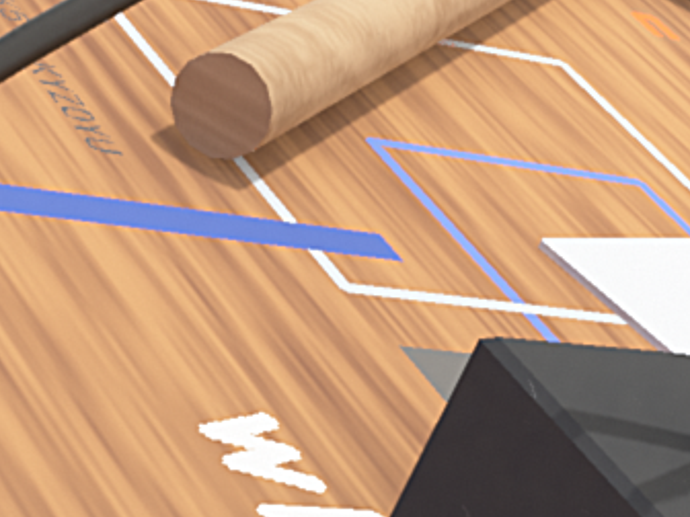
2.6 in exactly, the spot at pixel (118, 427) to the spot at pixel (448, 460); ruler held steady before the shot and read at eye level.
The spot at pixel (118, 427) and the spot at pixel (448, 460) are 2.6 in apart.
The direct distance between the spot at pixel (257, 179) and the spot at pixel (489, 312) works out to 2.6 in.
